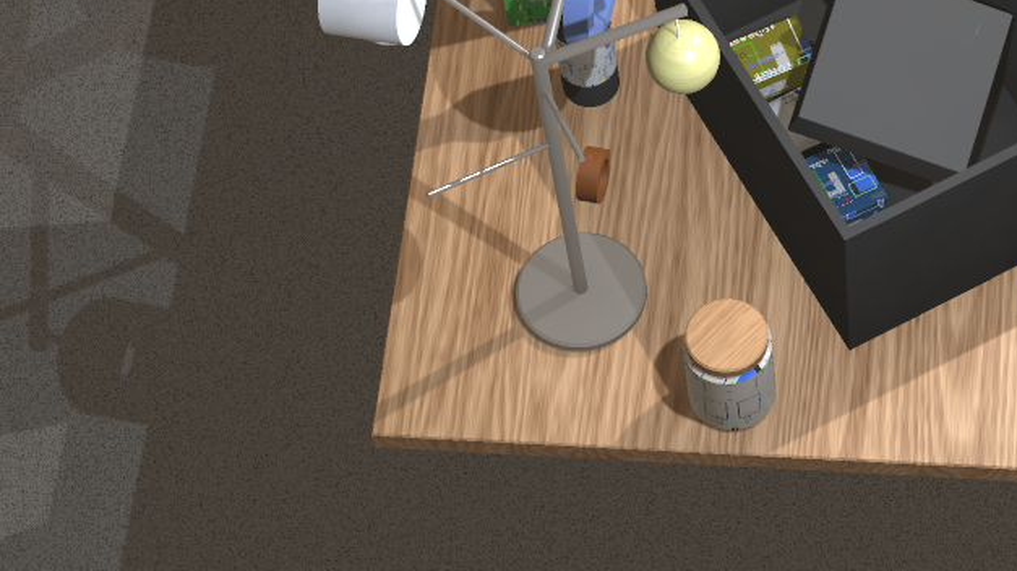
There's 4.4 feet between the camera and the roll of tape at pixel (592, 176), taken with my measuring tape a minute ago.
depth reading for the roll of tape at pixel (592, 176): 4.4 feet.
